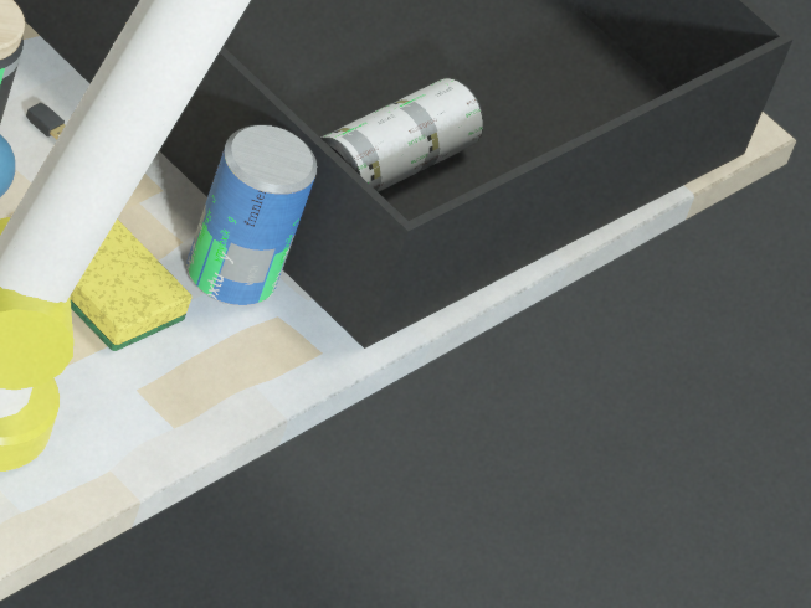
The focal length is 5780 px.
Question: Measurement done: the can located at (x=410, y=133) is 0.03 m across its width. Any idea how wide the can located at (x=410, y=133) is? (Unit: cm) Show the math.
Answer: Physical span ≈ 3.0 cm (given)
There's nothing to calculate: the width is 3.0 cm.
